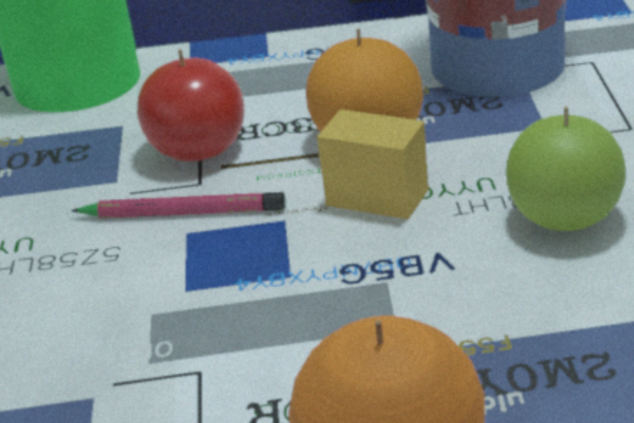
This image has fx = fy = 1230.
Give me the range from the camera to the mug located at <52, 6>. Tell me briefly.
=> Around 0.767 m.
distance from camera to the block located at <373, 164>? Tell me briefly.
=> Maybe 0.653 m.
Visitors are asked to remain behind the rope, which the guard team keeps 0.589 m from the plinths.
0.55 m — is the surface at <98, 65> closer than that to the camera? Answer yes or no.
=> No
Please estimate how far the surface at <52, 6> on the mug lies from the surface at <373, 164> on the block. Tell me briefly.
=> Roughly 0.243 m in a straight line.
